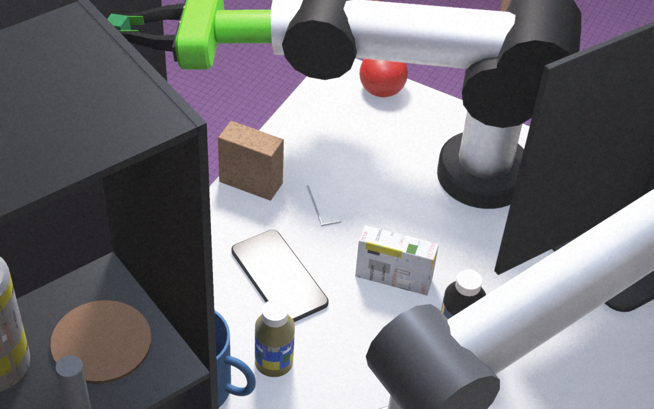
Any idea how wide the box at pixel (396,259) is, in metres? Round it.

0.1 m

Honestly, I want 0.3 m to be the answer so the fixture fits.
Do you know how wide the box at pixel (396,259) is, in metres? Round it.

0.1 m

